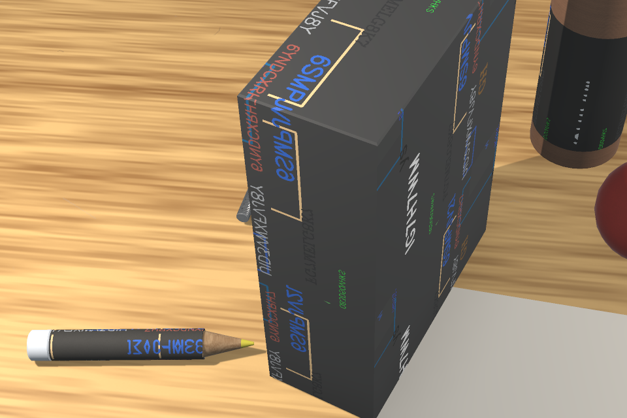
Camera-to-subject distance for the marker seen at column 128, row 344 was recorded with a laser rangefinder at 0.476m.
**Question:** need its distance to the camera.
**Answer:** 0.476m

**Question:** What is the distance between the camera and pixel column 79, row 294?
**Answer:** 0.512m

